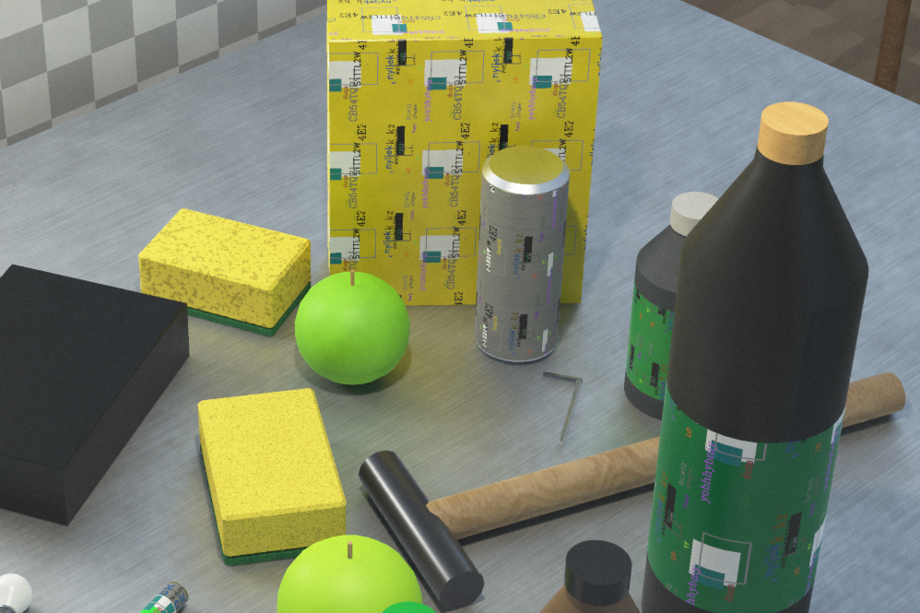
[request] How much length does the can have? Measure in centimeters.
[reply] 14 centimeters.
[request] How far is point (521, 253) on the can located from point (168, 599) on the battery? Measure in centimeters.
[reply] 31.3 centimeters.
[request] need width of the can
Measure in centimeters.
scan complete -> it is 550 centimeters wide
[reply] That 550 centimeters doesn't fit this picture. I'd estimate 5.1 centimeters.
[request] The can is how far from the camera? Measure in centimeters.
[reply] 124.2 centimeters.
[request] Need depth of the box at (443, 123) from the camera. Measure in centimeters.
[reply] 126.8 centimeters.
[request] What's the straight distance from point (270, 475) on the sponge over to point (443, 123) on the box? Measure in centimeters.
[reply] 26 centimeters.
